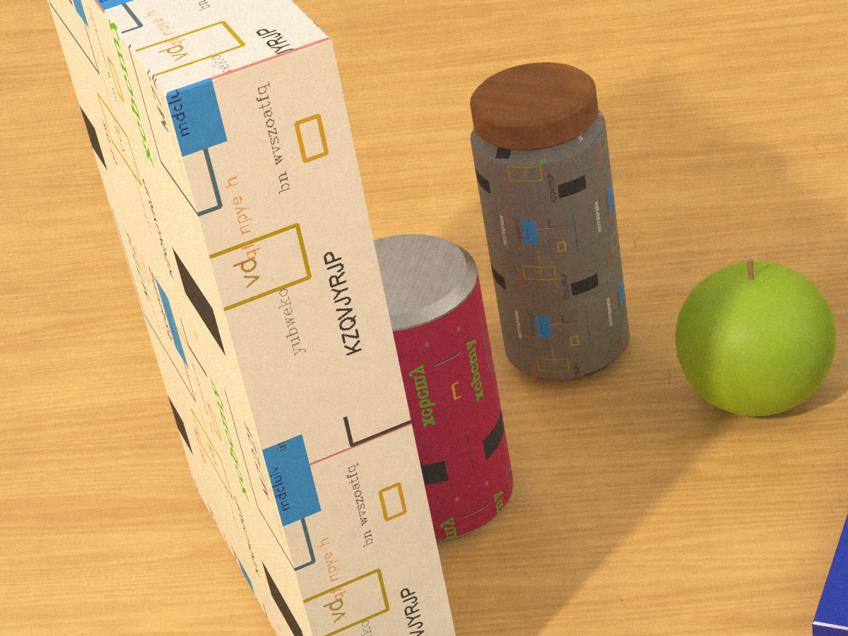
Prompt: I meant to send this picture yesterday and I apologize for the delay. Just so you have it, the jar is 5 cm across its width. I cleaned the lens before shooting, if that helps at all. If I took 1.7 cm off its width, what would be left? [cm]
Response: 3.3 cm

